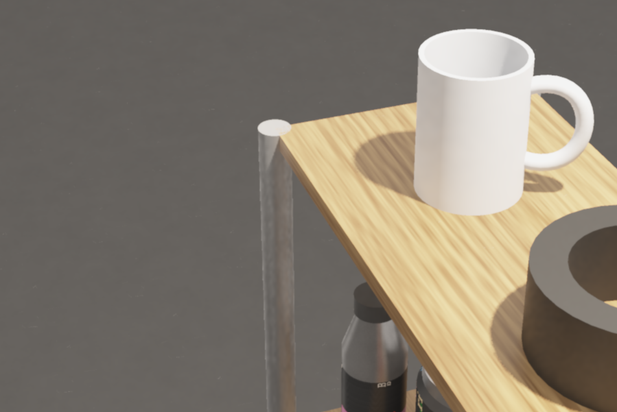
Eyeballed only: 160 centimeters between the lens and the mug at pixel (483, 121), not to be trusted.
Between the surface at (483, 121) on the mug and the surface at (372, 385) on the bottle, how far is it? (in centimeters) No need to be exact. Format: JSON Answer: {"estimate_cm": 24}
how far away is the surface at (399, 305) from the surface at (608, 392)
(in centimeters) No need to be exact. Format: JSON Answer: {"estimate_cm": 13}
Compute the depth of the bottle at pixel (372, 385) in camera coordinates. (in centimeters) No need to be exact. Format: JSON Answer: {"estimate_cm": 92}
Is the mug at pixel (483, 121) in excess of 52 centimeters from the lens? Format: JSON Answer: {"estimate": true}
